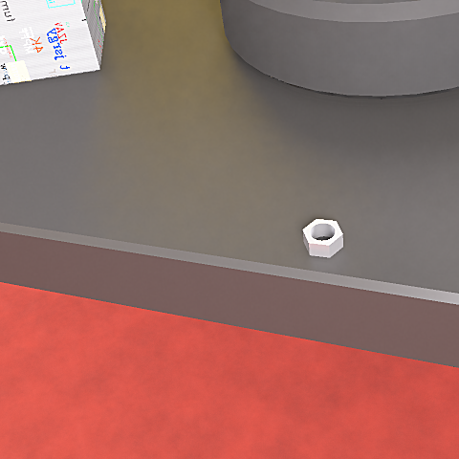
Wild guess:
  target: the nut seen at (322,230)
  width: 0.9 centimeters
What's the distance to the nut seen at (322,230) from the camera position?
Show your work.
Physical span ≈ 1.1 cm
Endpoints: (303, 238), (342, 238)
Span in pixels = 342 − 303 = 39 px
Focal length ≈ 790 px
Distance = focal length × physical span ÷ span in pixels = 790 × 1.1 ÷ 39 = 22.3 cm
